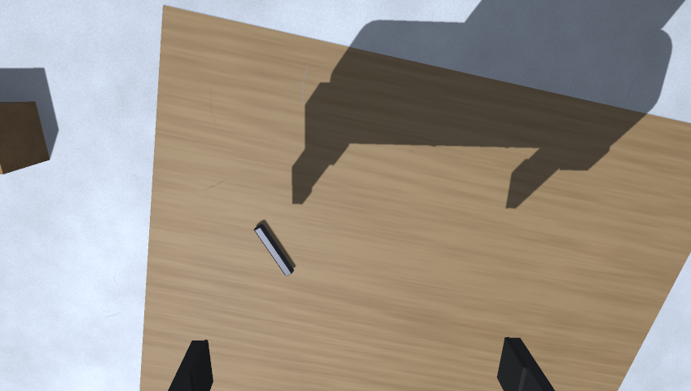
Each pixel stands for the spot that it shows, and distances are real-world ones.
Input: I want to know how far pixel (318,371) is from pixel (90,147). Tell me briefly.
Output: Going straight from pixel (318,371) to pixel (90,147) covers 175mm.
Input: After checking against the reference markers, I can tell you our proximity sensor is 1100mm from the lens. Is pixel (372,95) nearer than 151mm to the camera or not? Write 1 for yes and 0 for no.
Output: 0
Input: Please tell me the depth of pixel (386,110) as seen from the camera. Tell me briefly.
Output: The camera is separated from pixel (386,110) by 188mm.
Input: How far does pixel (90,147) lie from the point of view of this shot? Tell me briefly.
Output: The range from the camera to pixel (90,147) is 191mm.
